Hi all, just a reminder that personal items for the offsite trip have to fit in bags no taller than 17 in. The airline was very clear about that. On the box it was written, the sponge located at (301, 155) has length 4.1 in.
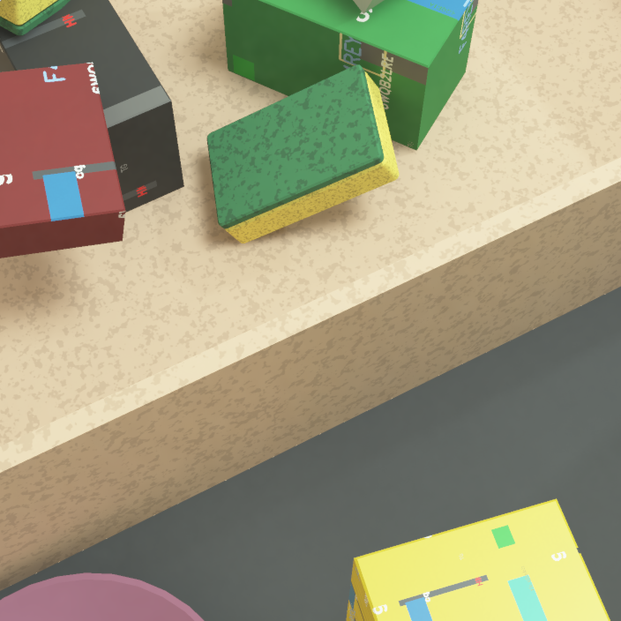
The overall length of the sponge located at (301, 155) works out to 4.1 in.
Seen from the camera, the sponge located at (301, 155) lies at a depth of 25.6 in.
